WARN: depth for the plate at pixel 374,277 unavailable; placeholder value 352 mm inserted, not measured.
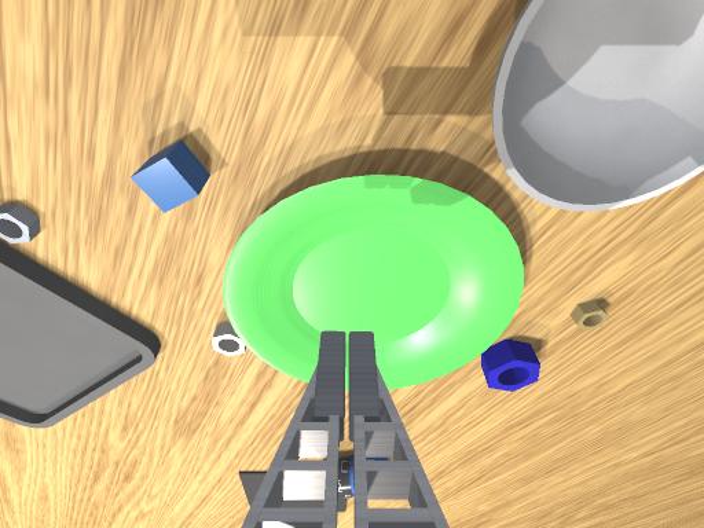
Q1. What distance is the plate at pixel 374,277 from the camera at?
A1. Estimated at 201 mm.

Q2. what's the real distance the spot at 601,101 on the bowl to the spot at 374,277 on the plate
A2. Around 125 mm, point to point.

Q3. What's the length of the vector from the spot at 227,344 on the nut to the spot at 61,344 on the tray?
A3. The distance is about 104 mm.

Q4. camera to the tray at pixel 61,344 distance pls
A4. It's roughly 233 mm from the lens.

